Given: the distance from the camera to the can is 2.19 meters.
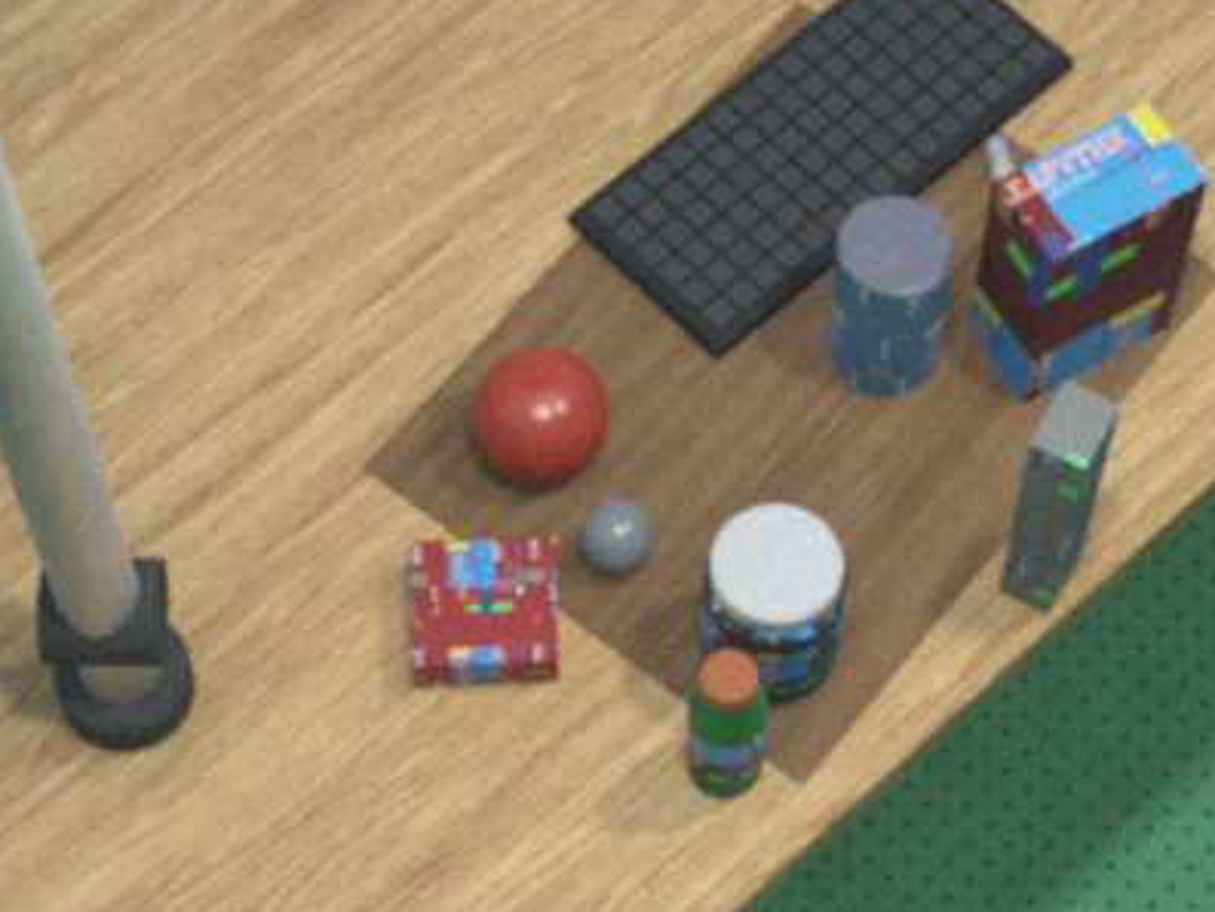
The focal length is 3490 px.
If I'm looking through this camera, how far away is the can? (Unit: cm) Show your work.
Depth = 219.0 cm (given)
There's nothing to calculate: the depth is 219.0 cm.
